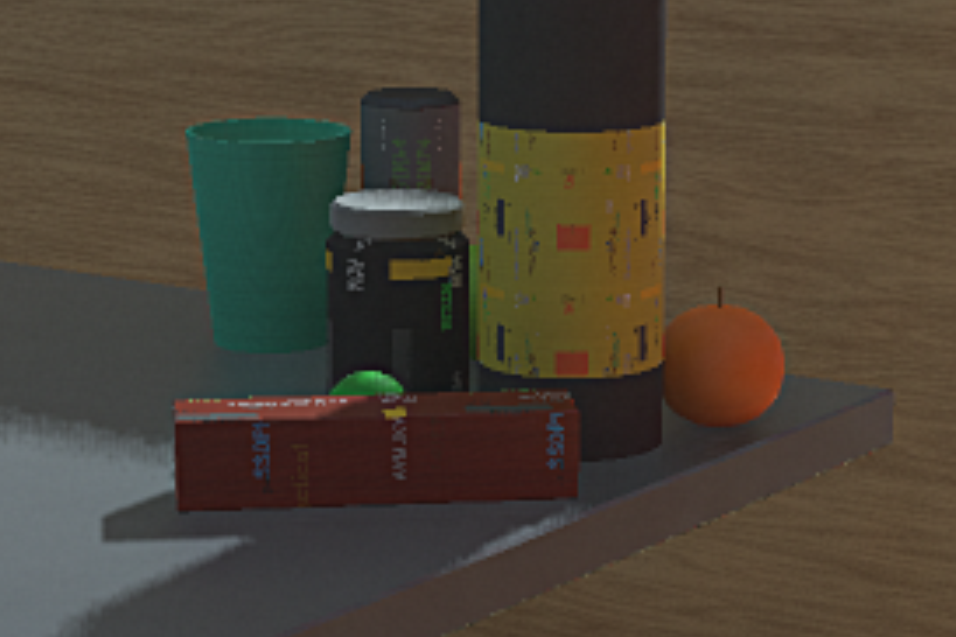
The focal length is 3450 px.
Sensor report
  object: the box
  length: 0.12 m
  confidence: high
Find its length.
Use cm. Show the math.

Physical span = 12.0 cm (from the question)
So the length is 12.0 cm.
